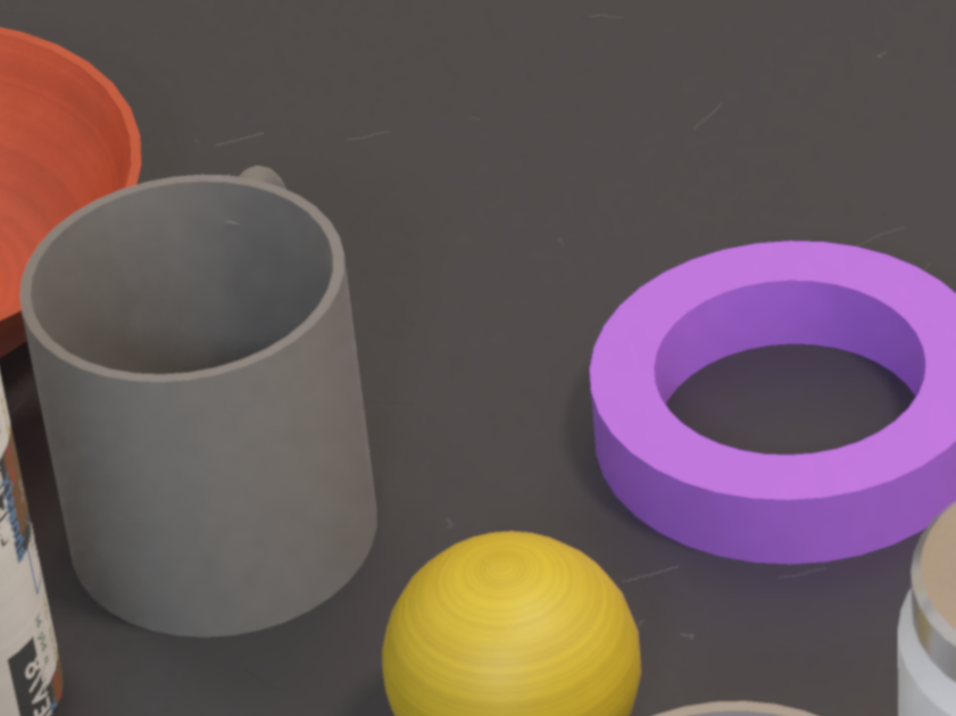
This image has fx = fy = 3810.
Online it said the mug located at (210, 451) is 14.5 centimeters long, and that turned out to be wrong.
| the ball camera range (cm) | 95.1 |
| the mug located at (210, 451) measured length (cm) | 12.8 |
